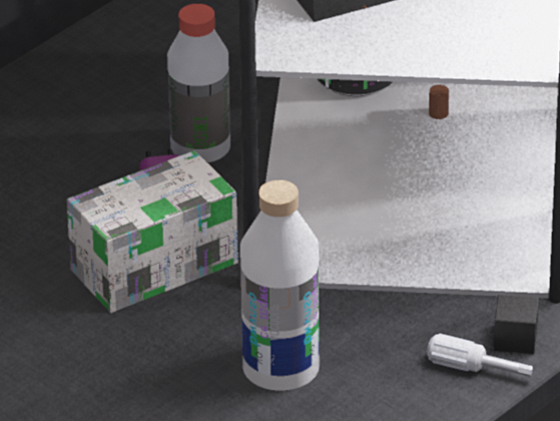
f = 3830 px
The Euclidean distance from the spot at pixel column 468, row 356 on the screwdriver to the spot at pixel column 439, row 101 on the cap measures 0.3 m.
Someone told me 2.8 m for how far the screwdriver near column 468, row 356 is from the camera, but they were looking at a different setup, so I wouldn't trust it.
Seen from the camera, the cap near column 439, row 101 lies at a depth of 3.3 m.
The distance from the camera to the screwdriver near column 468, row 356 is 3.1 m.
